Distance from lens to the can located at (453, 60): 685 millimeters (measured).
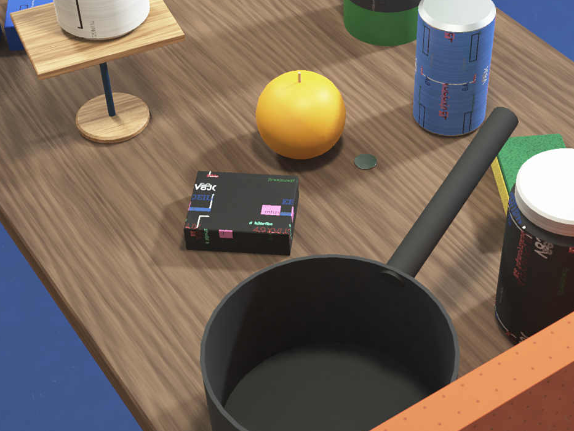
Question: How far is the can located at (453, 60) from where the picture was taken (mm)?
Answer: 685

